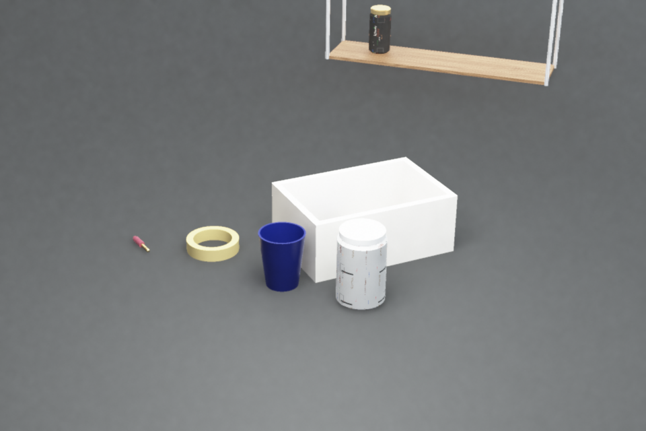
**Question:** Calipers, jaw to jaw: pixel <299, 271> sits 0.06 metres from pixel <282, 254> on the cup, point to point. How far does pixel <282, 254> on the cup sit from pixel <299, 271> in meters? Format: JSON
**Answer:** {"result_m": 0.06}

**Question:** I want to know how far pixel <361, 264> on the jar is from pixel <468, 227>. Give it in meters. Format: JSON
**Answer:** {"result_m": 0.41}

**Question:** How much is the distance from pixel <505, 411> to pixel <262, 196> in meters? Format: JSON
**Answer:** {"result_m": 0.84}

